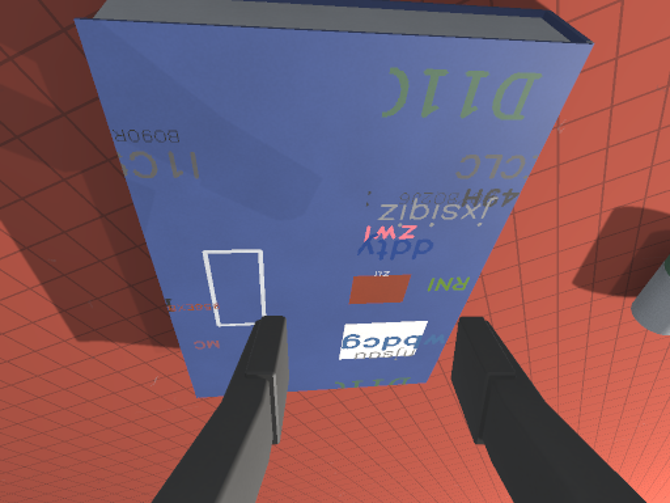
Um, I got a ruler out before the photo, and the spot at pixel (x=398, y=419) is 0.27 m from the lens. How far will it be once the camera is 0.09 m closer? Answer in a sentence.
It works out to 0.18 m.
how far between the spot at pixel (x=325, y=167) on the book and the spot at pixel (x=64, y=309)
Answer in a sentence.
The vector from the spot at pixel (x=325, y=167) on the book to the spot at pixel (x=64, y=309) has a length of 0.121 m.
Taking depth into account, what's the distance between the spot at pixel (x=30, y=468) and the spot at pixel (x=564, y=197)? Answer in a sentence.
The 3D distance between the spot at pixel (x=30, y=468) and the spot at pixel (x=564, y=197) comes to 0.323 m.
